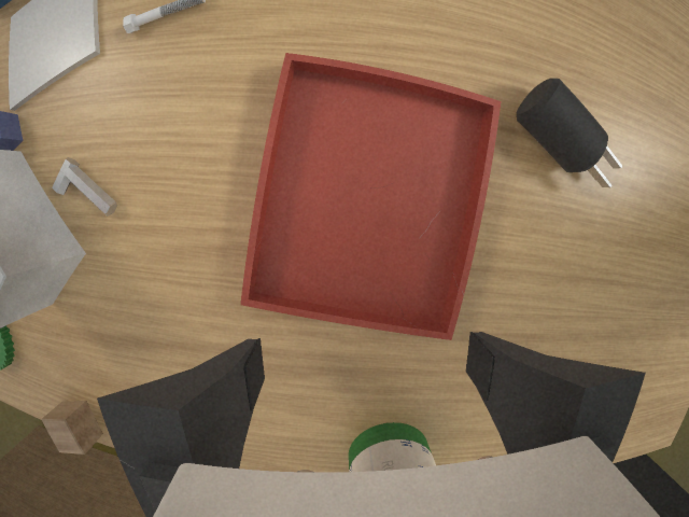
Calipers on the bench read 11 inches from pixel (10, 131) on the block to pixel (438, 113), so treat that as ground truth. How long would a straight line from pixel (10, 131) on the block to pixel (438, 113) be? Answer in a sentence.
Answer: As the crow flies, pixel (10, 131) on the block to pixel (438, 113) is 11 inches.
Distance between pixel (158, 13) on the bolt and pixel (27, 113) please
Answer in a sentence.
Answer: Measured point to point, pixel (158, 13) on the bolt and pixel (27, 113) are 4.9 inches apart.
